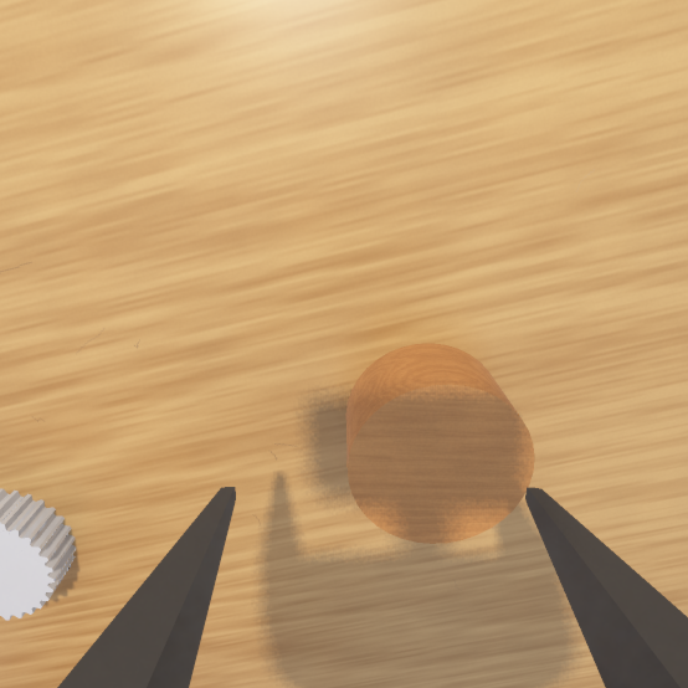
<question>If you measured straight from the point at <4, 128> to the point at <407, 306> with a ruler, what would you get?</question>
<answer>133 mm</answer>
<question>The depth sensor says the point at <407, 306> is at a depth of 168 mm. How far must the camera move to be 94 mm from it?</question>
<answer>74 mm</answer>
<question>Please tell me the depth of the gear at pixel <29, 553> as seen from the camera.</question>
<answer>182 mm</answer>
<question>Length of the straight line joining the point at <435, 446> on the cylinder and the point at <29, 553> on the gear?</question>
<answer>152 mm</answer>
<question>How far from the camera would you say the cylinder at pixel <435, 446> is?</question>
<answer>148 mm</answer>
